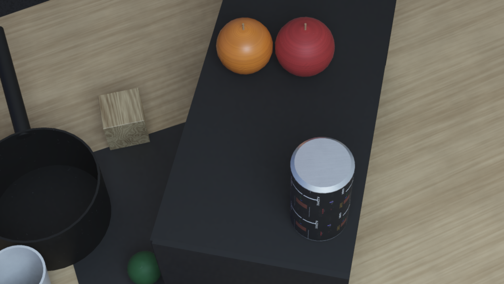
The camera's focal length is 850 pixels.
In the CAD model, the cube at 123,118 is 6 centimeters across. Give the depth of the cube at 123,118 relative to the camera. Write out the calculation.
Real span = 6.0 cm (your figure)
Edges: (102, 123), (144, 114)
Span in the image = sqrt((144 - 102)^2 + (123 - 114)^2) = 43 px
Depth = focal length * real span / span in the image = 850 * 6.0 / 43 = 118.6 cm
